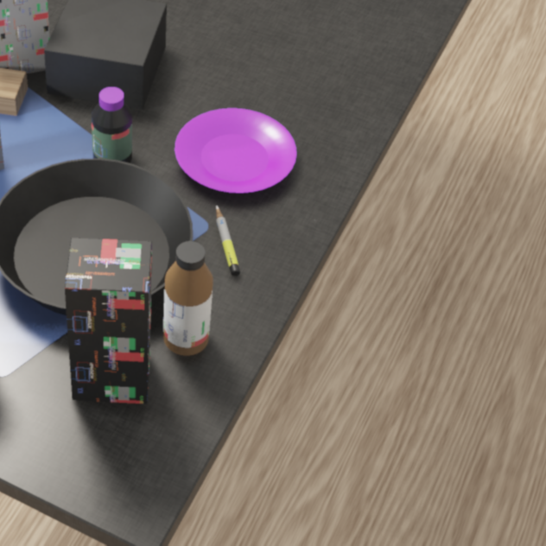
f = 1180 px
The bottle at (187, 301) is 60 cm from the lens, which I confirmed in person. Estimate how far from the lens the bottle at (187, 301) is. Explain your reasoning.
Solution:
Distance ≈ 60.0 cm, as given
So the depth is 60.0 cm.
